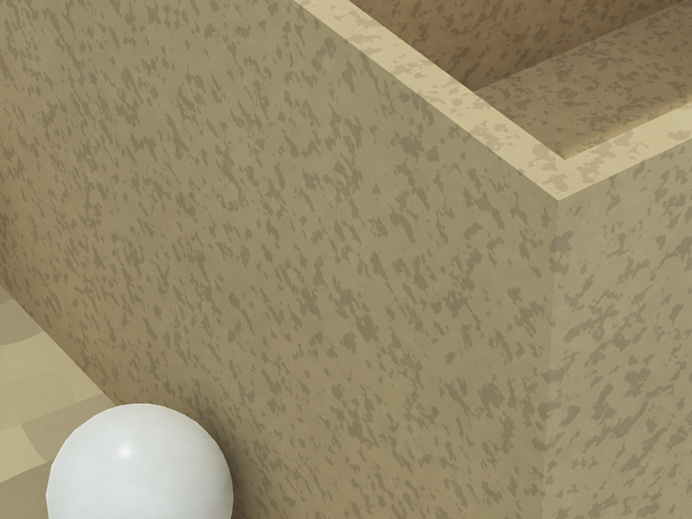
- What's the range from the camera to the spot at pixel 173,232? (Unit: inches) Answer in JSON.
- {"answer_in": 27.2}
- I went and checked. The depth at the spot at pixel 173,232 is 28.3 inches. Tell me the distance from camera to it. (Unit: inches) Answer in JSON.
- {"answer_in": 28.3}
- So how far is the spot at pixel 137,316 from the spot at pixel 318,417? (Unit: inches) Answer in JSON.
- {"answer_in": 4.3}
